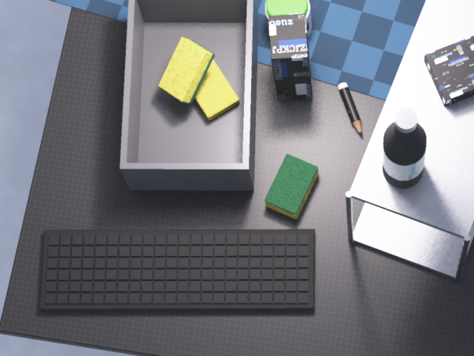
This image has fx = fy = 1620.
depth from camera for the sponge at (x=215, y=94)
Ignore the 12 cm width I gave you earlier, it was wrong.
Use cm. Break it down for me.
Real size ≈ 6.1 cm
Edge pixels: (196, 101), (227, 81)
Apparent size = √((227 - 196)² + (101 - 81)²) = 37 px
Depth = focal length · real size / apparent size = 1620 · 6.1 / 37 = 267.1 cm
